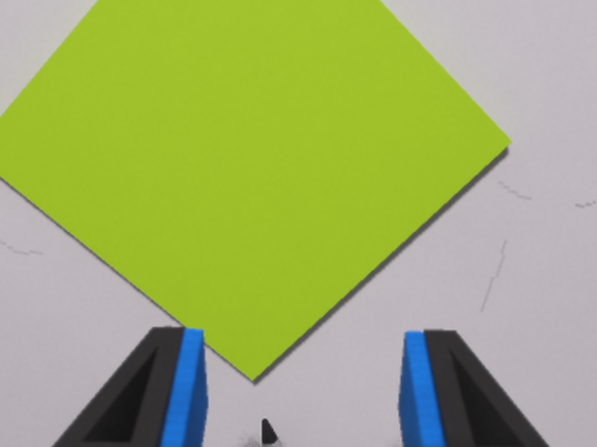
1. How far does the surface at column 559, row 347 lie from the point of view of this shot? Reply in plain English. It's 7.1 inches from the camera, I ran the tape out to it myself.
The answer is 7.1 inches.
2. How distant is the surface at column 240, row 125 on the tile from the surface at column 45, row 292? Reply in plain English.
I get 2.1 inches.
